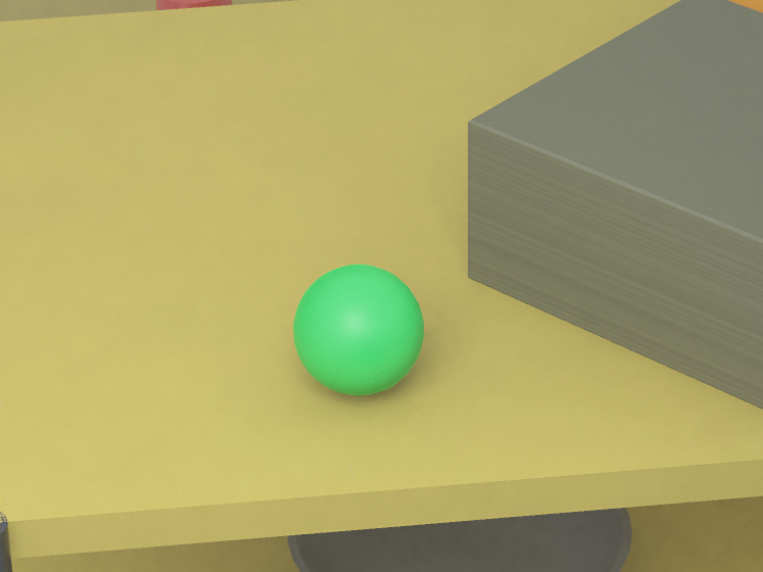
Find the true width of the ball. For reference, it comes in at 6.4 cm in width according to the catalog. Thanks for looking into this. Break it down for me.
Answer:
Physical size ≈ 6.4 cm (from the question)
Answer: 6.4 cm
